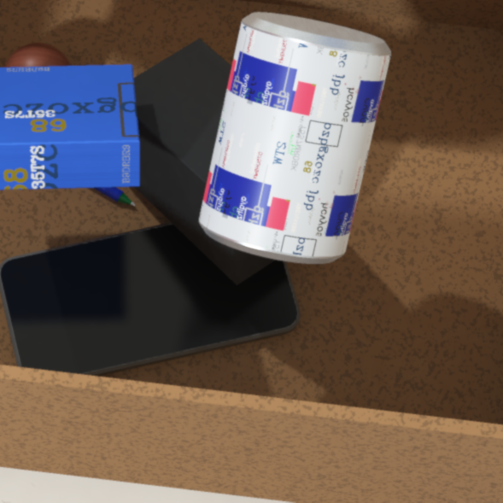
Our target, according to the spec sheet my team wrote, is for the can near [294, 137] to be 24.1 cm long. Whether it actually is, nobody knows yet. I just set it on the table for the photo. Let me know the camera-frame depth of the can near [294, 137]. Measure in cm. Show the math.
Physical size: about 11.9 cm
Edge pixels: (268, 257), (319, 21)
Size in the image = sqrt((319 - 268)^2 + (257 - 21)^2) = 241 px
Focal length: about 2070 px
Distance = focal length * physical size / size in the image = 2070 * 11.9 / 241 = 102.2 cm
